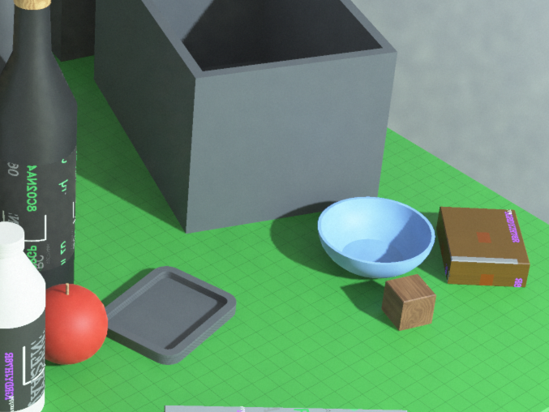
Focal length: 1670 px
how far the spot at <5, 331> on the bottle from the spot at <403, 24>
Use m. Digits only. 1.06
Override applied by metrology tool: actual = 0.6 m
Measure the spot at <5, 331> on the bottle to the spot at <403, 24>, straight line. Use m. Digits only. 0.6
